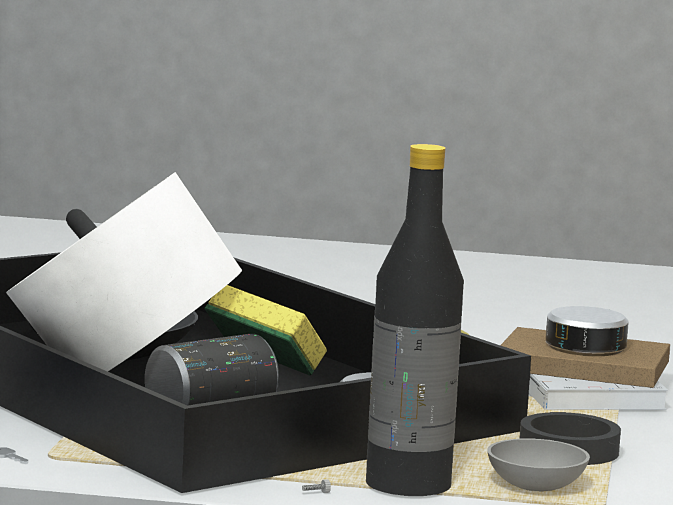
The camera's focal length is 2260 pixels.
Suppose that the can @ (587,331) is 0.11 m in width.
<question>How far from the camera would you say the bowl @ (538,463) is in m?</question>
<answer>About 2.69 m</answer>
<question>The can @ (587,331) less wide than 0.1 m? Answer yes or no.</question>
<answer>No</answer>
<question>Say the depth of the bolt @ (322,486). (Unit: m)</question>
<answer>About 2.58 m</answer>
